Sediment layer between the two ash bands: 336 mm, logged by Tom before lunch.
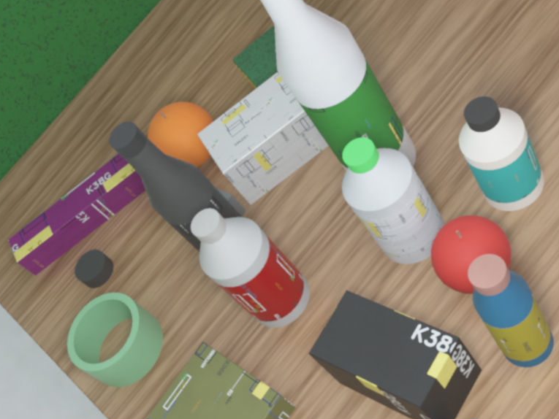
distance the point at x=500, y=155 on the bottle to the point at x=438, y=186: 131 mm
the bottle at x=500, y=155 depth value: 824 mm
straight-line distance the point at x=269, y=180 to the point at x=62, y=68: 426 mm
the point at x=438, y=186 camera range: 947 mm
